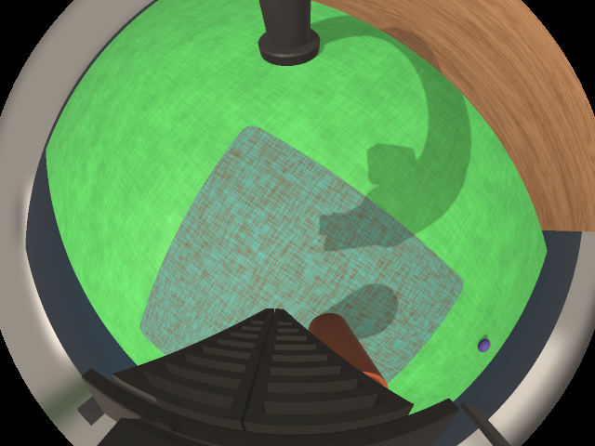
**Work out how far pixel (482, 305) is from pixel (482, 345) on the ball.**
approx 8.2 centimeters

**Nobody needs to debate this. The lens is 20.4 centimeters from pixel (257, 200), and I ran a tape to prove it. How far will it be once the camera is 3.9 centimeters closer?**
It works out to 16.5 centimeters.

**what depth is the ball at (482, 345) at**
Depth: 17.9 centimeters.

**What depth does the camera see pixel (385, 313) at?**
The camera is 19.9 centimeters from pixel (385, 313).

